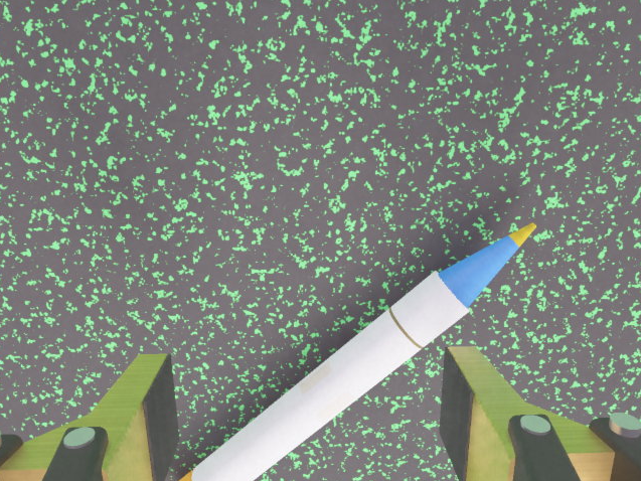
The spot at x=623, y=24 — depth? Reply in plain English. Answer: I'd say 11.3 centimetres.
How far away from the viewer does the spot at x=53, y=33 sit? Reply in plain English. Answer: I'd say 11.3 centimetres.
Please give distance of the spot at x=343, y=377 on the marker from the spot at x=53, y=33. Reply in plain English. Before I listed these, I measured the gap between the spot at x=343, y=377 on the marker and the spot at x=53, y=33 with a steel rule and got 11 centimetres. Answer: From what you told me, 11 centimetres.
